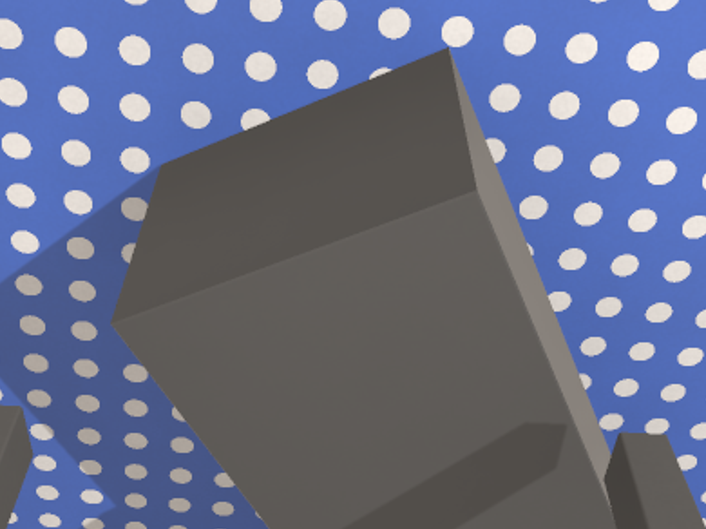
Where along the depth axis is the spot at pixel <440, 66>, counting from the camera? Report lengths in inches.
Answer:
6.1 in
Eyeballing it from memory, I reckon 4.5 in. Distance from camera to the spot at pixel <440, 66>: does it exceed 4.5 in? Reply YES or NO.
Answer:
YES
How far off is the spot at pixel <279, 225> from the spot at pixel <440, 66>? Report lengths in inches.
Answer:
1.6 in
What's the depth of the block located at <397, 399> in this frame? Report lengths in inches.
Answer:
5.7 in
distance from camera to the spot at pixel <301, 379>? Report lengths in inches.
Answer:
5.6 in
